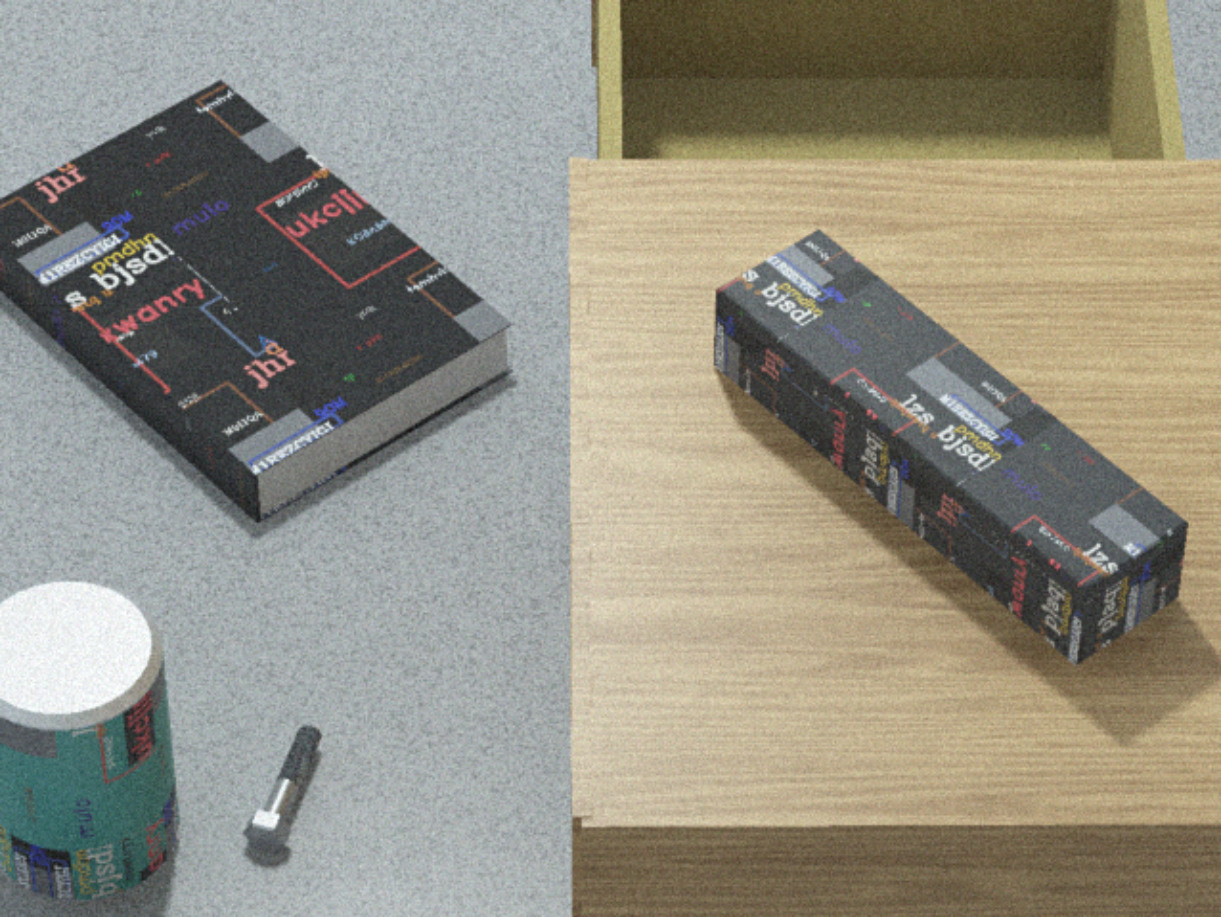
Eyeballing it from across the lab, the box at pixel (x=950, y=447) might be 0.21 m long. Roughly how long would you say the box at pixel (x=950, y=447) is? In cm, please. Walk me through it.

Distance from the camera ≈ 157.7 cm
Endpoints: (745, 273), (1153, 612)
Size in the image = √((1153 - 745)² + (612 - 273)²) = 530 px
Focal length ≈ 4840 px
Real size = distance from the camera · size in the image / focal length = 157.7 · 530 / 4840 = 17.3 cm
